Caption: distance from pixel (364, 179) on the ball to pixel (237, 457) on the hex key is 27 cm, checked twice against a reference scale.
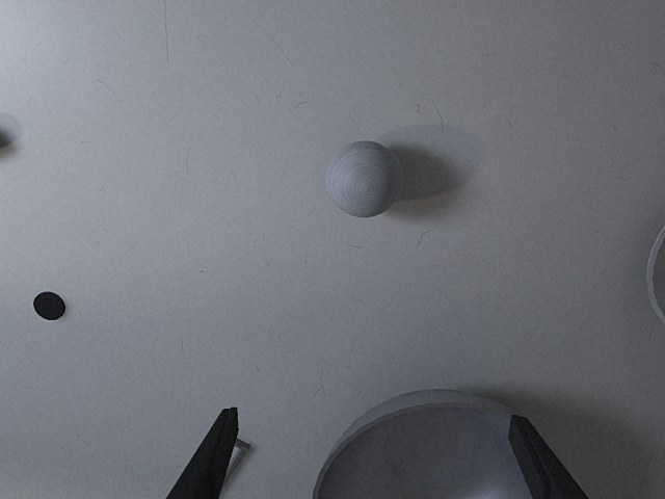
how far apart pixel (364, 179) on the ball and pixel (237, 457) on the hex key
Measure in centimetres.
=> 27 cm
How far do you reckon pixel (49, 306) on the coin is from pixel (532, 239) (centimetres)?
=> 36.5 cm
